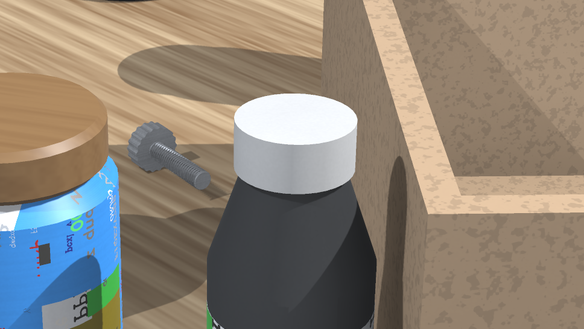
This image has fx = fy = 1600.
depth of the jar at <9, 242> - 40.8 centimeters
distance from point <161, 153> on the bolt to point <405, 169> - 24.9 centimeters
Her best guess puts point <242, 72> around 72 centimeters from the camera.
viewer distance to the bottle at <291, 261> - 38.5 centimeters
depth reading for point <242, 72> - 74.2 centimeters
